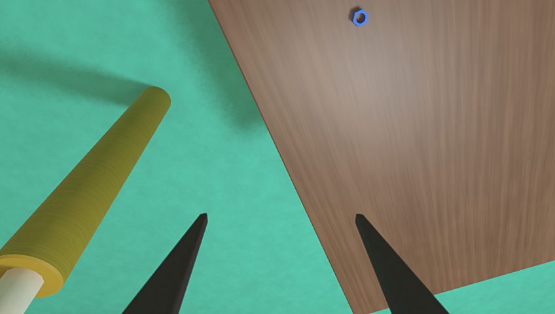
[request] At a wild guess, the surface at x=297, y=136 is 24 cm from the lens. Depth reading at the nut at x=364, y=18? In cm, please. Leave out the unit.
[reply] 26.7
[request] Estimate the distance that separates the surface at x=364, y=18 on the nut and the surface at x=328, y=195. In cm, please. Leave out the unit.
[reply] 20.9
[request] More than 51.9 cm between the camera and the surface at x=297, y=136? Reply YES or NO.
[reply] NO
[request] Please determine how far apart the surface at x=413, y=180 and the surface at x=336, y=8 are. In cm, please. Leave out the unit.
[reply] 23.4
